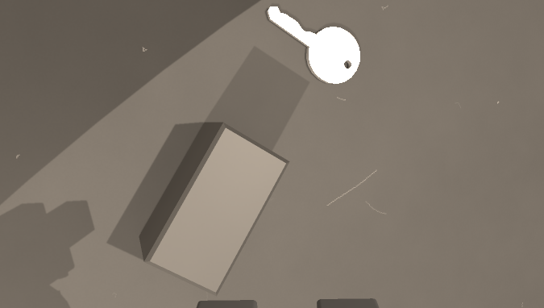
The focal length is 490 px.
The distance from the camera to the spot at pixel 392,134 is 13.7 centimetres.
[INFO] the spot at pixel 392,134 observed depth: 13.7 centimetres
